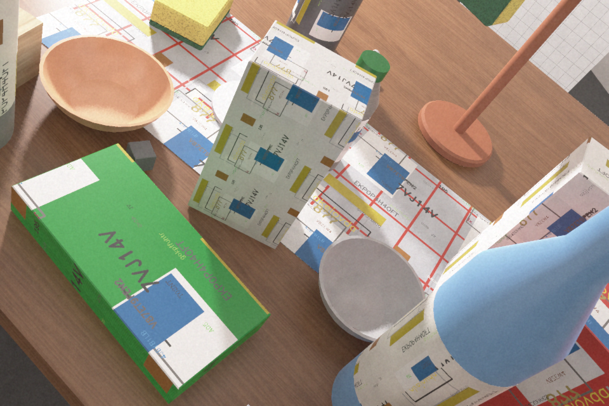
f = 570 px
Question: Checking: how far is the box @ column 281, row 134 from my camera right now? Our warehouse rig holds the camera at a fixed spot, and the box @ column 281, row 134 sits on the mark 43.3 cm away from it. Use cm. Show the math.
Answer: Depth ≈ 43.3 cm (your figure)
There's nothing to calculate: the depth is 43.3 cm.
